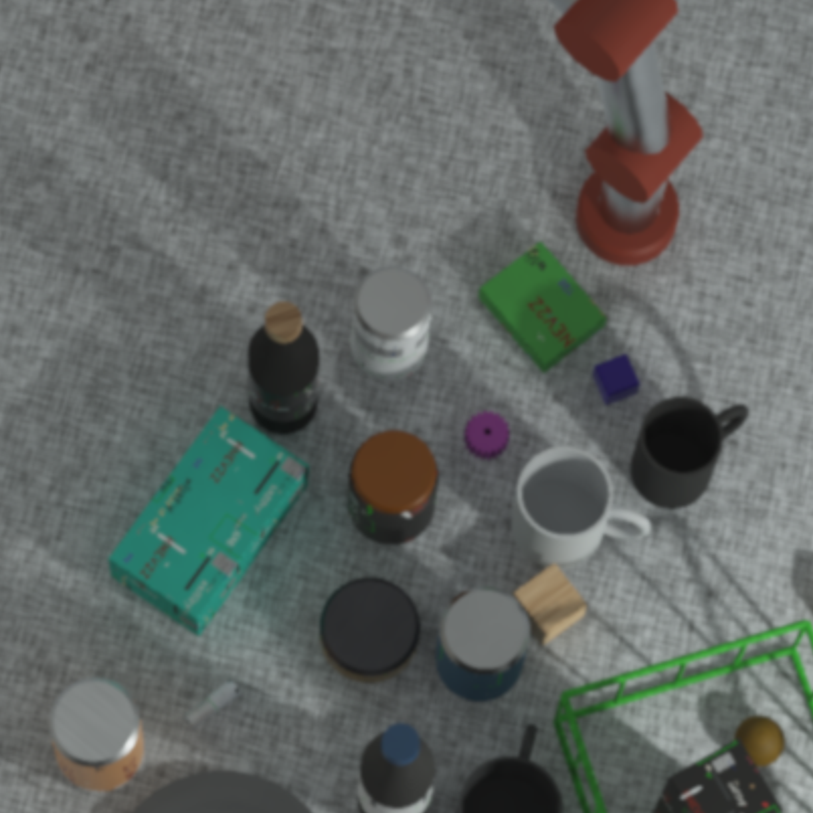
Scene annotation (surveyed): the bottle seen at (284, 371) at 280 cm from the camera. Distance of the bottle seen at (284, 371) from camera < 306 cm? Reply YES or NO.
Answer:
YES
